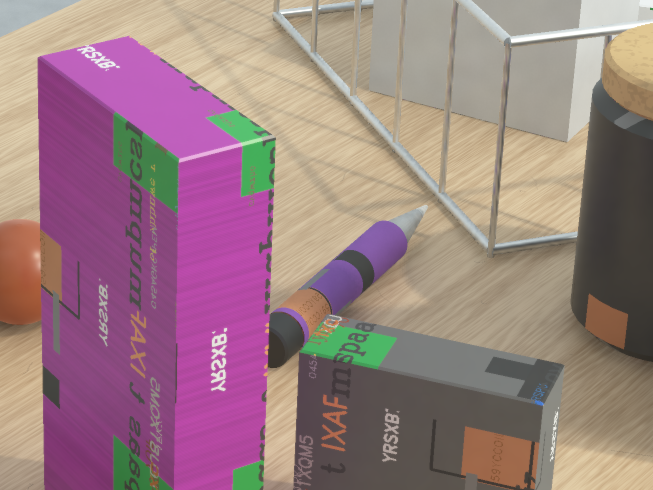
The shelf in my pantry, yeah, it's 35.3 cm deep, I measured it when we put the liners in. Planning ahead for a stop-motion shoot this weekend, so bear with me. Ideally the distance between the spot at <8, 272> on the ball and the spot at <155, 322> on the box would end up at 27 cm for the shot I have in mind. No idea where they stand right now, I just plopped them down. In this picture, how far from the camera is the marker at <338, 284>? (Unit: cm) 100.8 cm
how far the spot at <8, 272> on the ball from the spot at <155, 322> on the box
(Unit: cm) 20.5 cm
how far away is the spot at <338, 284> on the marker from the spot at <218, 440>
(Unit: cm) 21.4 cm
